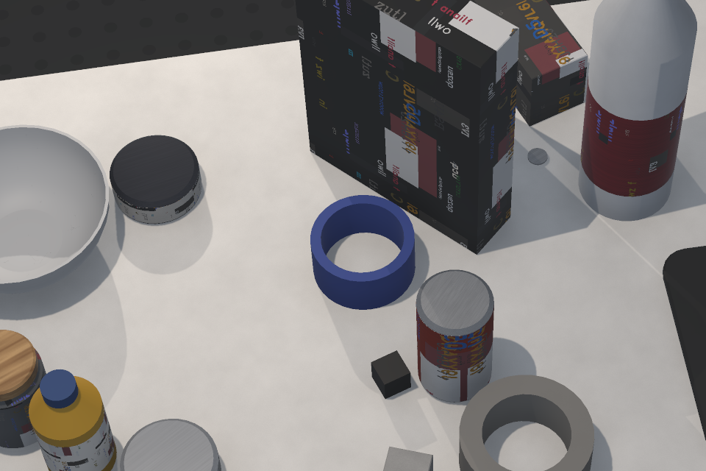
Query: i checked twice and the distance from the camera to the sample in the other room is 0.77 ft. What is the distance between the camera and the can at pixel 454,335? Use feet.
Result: 5.3 ft.
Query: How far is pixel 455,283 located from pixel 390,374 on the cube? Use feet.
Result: 0.4 ft.
